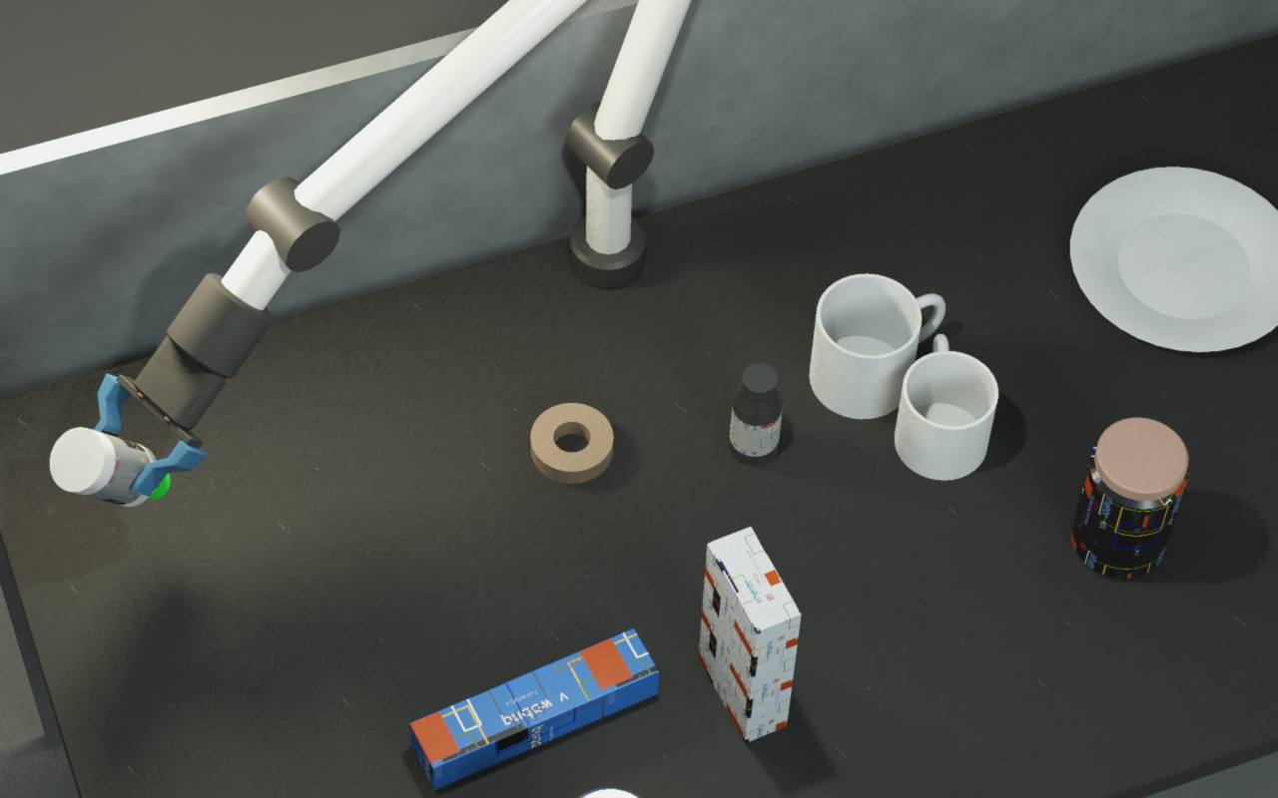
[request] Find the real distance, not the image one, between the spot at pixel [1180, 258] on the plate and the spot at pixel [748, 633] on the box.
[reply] 65 cm
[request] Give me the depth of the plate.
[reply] 271 cm
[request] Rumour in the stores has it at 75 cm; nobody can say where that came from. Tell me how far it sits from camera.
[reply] 271 cm
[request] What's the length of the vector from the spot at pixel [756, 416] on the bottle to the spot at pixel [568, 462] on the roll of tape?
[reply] 17 cm
